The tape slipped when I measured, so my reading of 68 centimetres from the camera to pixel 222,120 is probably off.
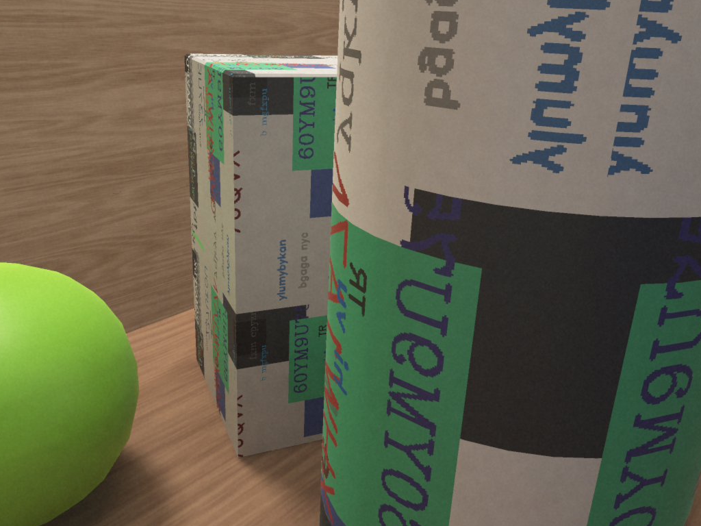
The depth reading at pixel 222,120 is 19 centimetres.
